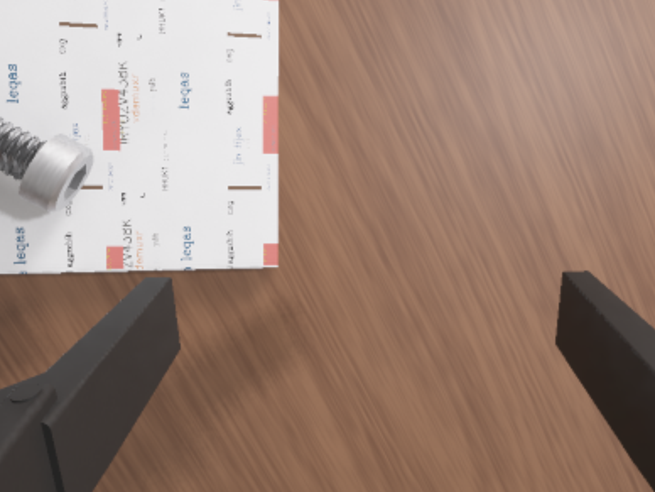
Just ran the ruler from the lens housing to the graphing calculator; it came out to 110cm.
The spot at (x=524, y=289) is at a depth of 23.8cm.
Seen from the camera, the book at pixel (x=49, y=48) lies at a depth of 18.4cm.
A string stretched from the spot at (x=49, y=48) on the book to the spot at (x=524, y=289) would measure 21.3cm.
